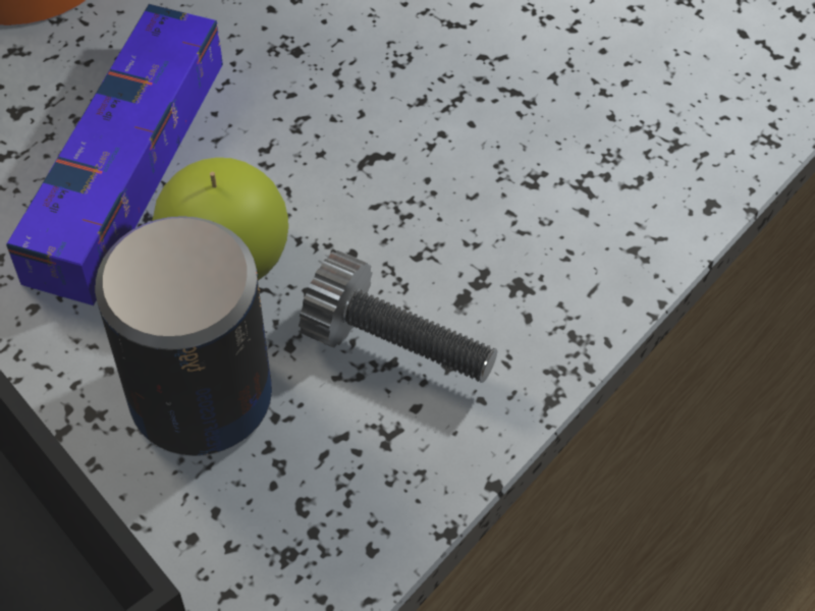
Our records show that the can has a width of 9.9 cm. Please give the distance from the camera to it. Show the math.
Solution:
Actual size ≈ 9.9 cm (your figure)
Endpoints: (113, 357), (261, 315)
Size in pixels = √((261 − 113)² + (357 − 315)²) = 154 px
Focal length ≈ 1490 px
Depth = focal length × actual size / size in pixels = 1490 × 9.9 / 154 = 95.8 cm
